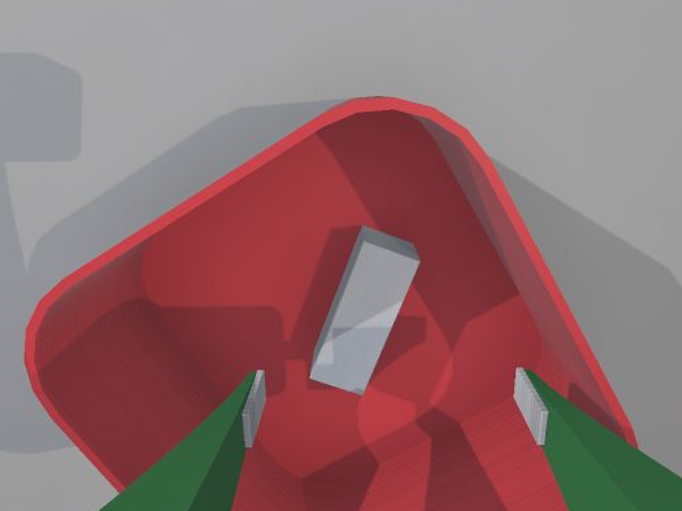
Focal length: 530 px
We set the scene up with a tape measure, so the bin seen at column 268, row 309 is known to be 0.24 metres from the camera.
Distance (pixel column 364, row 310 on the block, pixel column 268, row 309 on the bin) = 0.052 metres
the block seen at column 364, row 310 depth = 0.211 metres
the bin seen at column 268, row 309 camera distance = 0.24 metres
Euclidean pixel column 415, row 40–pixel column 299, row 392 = 0.164 metres
